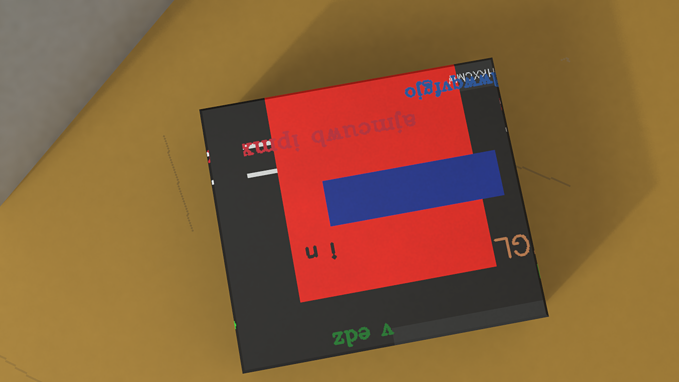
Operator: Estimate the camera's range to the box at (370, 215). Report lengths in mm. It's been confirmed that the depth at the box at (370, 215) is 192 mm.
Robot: 192 mm
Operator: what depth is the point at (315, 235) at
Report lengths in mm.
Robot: 191 mm
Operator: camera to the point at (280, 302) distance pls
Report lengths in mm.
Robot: 189 mm
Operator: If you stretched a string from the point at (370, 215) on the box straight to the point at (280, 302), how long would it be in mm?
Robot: 25 mm
